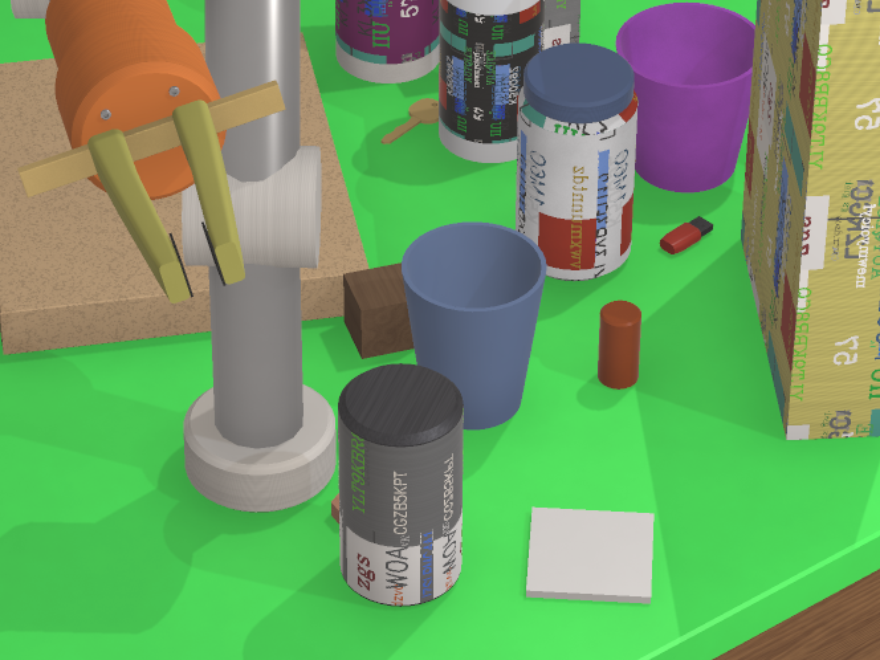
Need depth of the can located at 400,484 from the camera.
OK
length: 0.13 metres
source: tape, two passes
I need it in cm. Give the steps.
Real size = 13.0 cm (as stated)
Endpoints: (400, 363), (400, 606)
Apparent size = 606 - 363 = 243 px
Focal length ~ 3710 px
Depth = focal length * real size / apparent size = 3710 * 13.0 / 243 = 198.5 cm
